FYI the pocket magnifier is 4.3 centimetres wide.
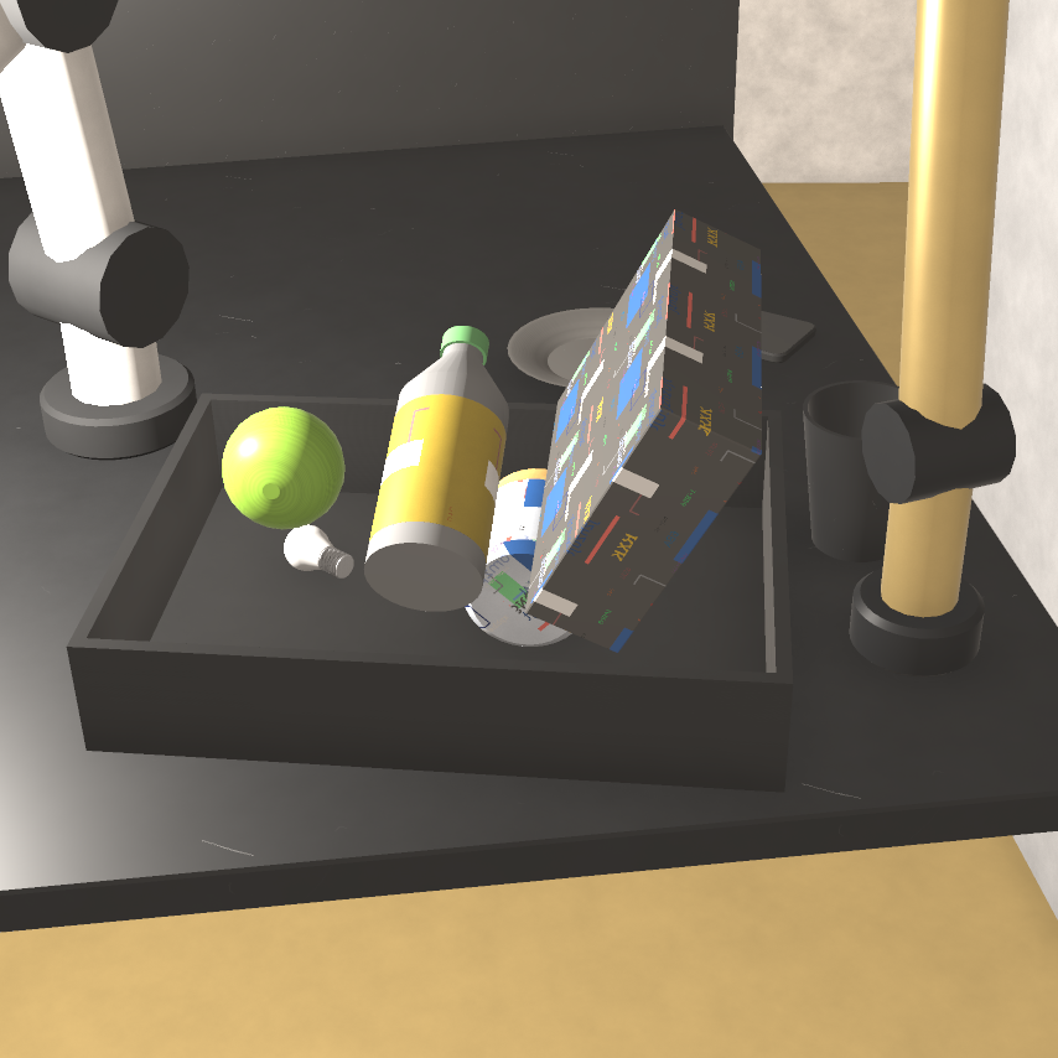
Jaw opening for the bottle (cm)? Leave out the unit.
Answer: 6.8
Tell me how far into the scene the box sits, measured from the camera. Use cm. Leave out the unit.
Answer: 91.1
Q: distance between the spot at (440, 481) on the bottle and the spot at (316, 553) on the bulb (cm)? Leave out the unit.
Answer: 15.9
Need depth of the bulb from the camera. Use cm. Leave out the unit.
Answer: 115.5
